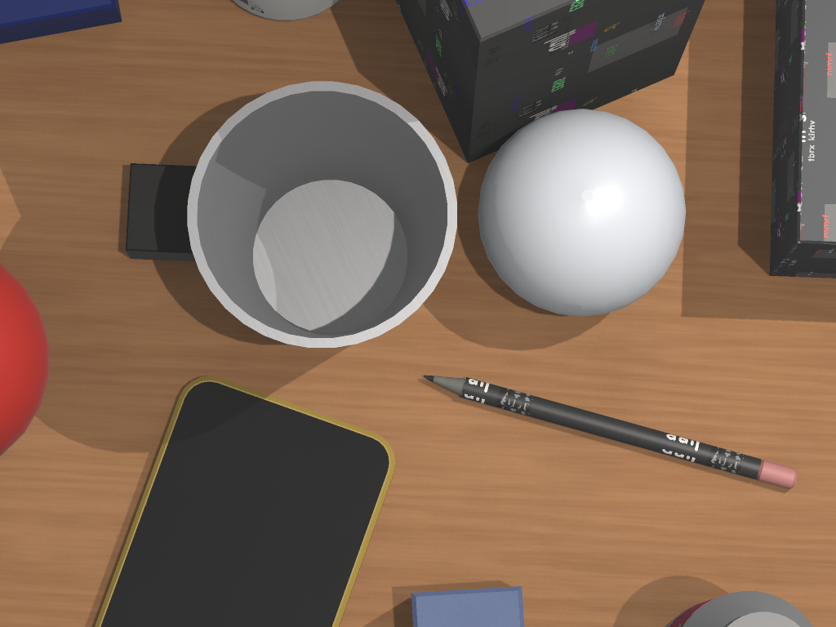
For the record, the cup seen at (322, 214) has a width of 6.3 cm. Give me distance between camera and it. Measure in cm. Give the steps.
Physical size ≈ 6.3 cm (from the question)
Endpoints: (188, 214), (456, 214)
Size in pixels = 456 - 188 = 268 px
Focal length ≈ 3060 px
Depth = focal length * physical size / size in pixels = 3060 * 6.3 / 268 = 71.9 cm
